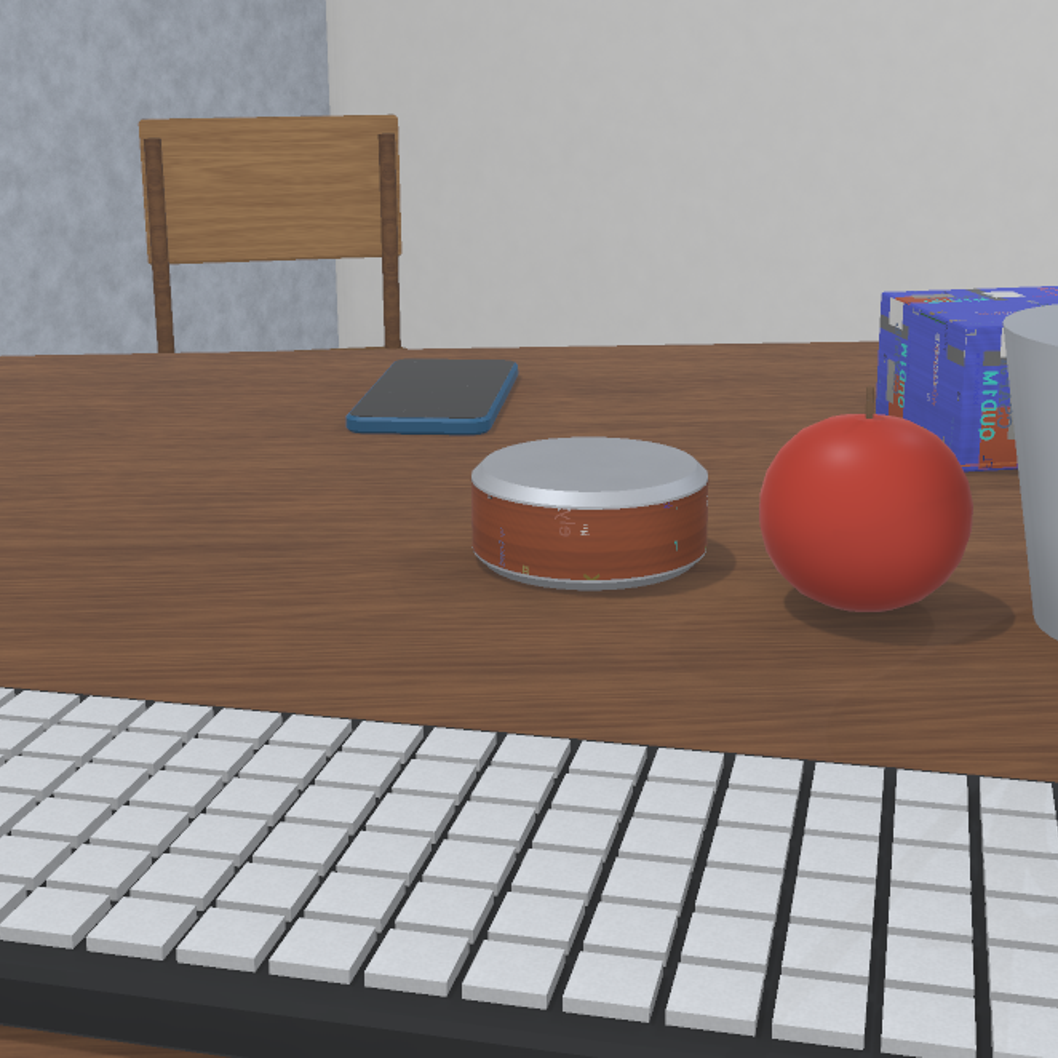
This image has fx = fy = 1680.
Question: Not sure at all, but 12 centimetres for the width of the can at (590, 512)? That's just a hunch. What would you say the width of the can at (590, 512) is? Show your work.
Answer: Distance: about 58.4 cm
Edge pixels: (472, 513), (707, 513)
Size in the image = 707 - 472 = 235 px
Physical size = distance * size in the image / focal length = 58.4 * 235 / 1680 = 8.2 cm
